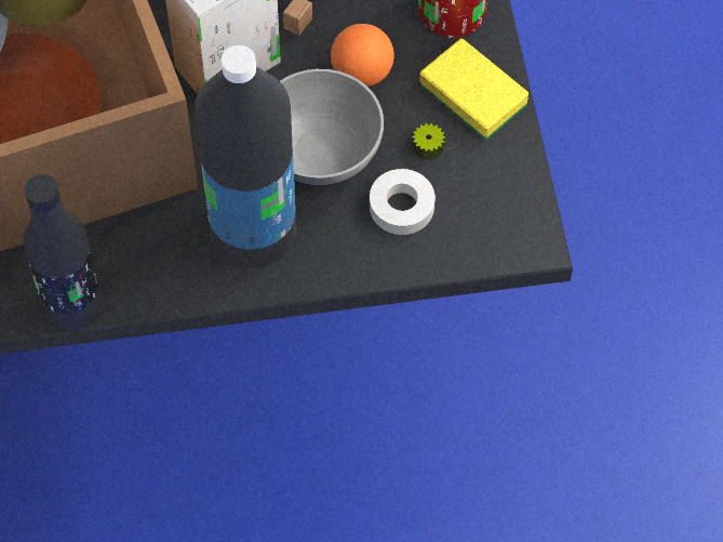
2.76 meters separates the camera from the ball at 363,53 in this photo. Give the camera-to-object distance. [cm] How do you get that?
Depth ≈ 276.0 cm (from the question)
Answer: 276.0 cm
